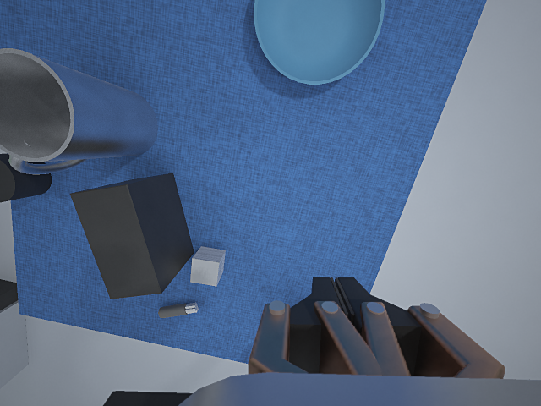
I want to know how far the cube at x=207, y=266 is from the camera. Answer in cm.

The camera sees the cube at x=207, y=266 at a depth of 27.3 cm.

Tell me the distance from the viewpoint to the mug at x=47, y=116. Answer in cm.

The camera is separated from the mug at x=47, y=116 by 21 cm.

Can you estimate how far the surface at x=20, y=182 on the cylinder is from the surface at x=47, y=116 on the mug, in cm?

Straight-line distance, the surface at x=47, y=116 on the mug to the surface at x=20, y=182 on the cylinder: 10.6 cm.

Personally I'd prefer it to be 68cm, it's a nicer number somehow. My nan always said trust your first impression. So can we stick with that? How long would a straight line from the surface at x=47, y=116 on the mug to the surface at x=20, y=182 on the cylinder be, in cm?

The Euclidean distance from the surface at x=47, y=116 on the mug to the surface at x=20, y=182 on the cylinder measures 10.6 cm.

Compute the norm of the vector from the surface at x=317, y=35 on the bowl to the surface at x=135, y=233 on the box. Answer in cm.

A straight line from the surface at x=317, y=35 on the bowl to the surface at x=135, y=233 on the box would be 27.1 cm long.

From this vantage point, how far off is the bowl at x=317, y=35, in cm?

In camera coordinates, the bowl at x=317, y=35 has a depth of 23.4 cm.

